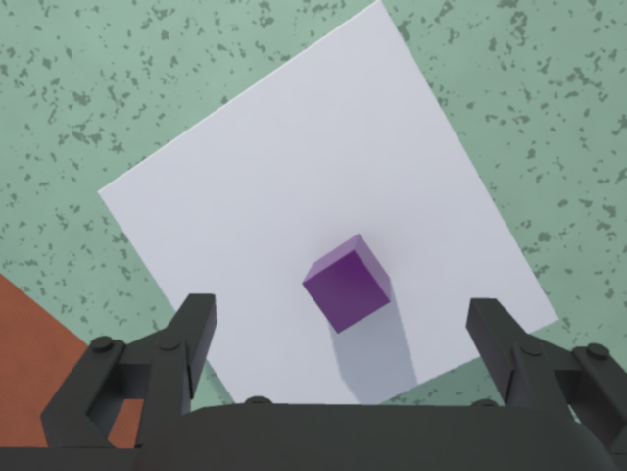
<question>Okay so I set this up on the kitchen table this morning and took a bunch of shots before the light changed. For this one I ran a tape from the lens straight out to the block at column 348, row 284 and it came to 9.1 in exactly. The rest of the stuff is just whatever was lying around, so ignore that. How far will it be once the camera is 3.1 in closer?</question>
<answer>6 in.</answer>
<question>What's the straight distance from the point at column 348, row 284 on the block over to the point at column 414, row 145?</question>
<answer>3.2 in.</answer>
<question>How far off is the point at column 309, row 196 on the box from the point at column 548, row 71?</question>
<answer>7.9 in.</answer>
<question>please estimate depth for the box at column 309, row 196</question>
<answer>10.4 in.</answer>
